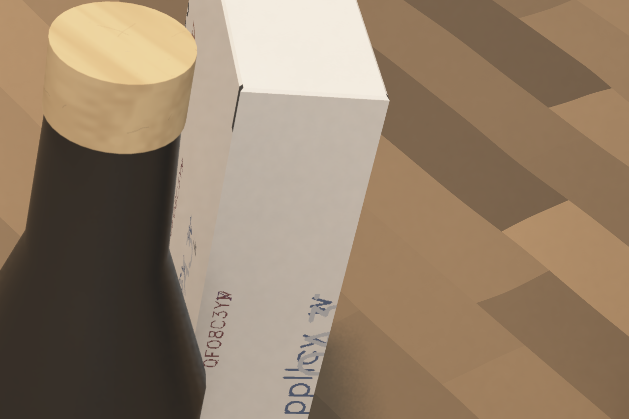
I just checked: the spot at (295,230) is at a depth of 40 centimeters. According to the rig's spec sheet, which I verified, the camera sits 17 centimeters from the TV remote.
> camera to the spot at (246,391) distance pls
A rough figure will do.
43 centimeters
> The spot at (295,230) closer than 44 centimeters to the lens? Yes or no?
yes
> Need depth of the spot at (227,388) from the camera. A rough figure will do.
43 centimeters
